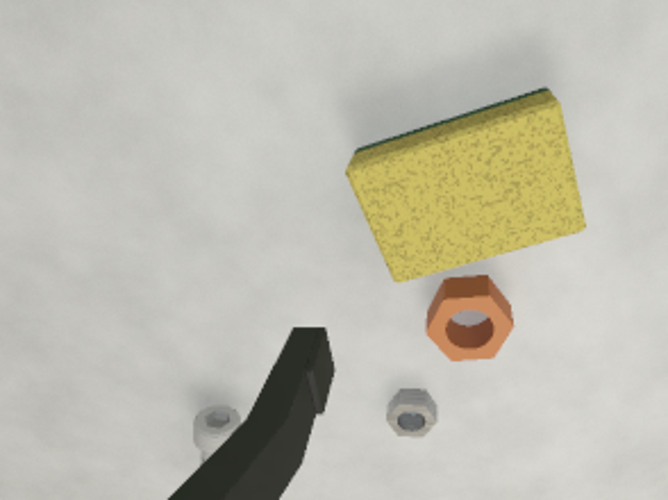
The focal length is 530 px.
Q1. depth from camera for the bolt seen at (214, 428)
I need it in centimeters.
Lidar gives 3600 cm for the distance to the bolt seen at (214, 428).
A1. I think there's been a mix-up: it looks like 31.6 cm, not 3600 cm.

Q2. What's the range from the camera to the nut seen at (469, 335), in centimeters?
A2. Around 26.6 cm.

